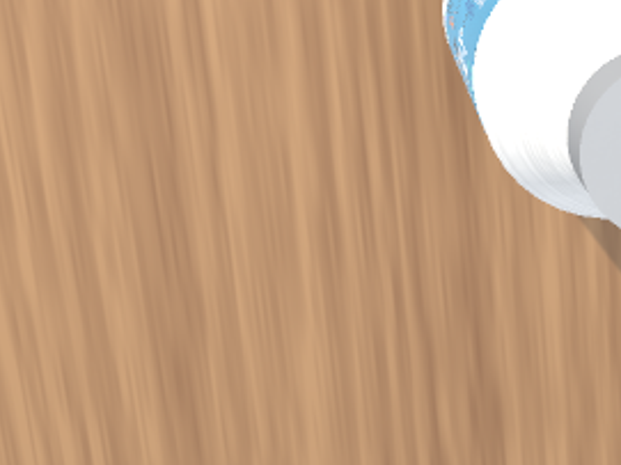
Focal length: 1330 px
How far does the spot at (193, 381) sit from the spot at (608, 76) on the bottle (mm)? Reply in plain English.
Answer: It comes to 218 millimeters.
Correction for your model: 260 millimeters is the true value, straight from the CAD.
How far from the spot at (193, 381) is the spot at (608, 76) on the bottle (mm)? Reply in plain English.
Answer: It comes to 260 millimeters.
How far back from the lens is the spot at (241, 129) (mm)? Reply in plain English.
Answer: 450 millimeters from the camera.
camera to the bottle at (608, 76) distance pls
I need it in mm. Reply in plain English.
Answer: The camera is 253 millimeters from the bottle at (608, 76).
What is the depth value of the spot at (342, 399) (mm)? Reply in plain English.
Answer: The camera is 479 millimeters from the spot at (342, 399).
